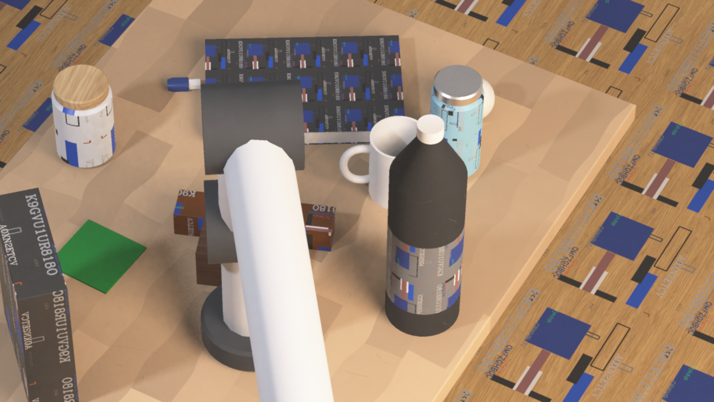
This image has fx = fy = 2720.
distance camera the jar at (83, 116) Maybe 3.28 m.
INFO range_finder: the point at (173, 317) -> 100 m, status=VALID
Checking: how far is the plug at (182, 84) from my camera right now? 3.44 m.
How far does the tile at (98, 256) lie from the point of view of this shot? Approximately 3.26 m.
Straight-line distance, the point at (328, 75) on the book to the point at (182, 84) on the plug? Estimated: 0.18 m.
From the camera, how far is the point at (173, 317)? That 100 m doesn't fit this picture. I'd estimate 3.2 m.
